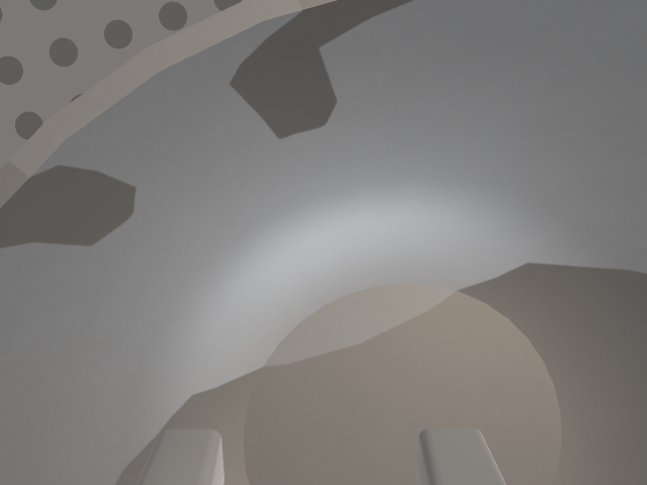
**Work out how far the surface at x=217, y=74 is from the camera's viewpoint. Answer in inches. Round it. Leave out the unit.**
4

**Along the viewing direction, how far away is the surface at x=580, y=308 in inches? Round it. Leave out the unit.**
6

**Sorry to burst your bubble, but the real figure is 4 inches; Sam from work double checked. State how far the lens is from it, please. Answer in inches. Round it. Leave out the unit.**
4

